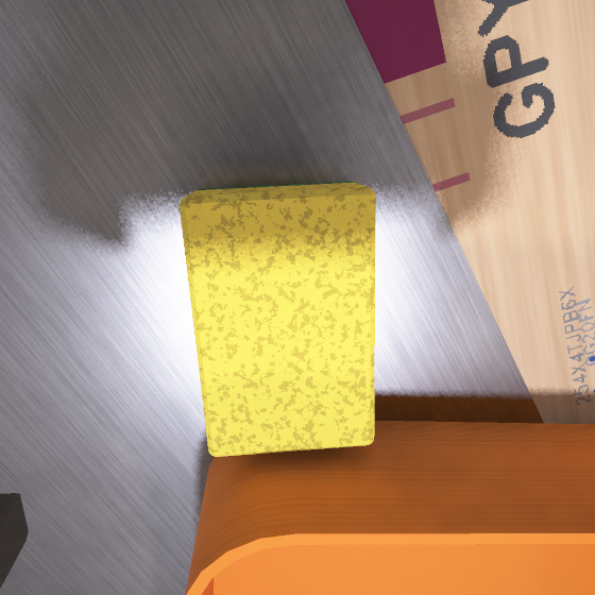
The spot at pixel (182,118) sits 0.159 m from the camera.
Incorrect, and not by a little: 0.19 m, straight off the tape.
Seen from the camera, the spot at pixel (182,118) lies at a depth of 0.19 m.
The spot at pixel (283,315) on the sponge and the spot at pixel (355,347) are 0.032 m apart.
